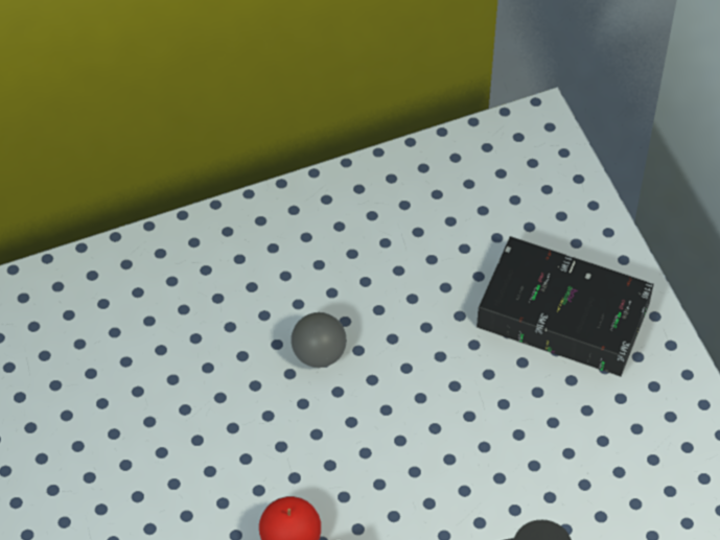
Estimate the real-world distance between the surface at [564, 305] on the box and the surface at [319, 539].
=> 0.36 metres
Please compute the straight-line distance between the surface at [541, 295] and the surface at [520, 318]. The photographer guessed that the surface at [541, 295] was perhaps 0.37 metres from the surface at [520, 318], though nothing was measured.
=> 0.04 metres
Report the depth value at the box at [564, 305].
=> 2.2 metres
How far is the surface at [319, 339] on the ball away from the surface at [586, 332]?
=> 0.27 metres
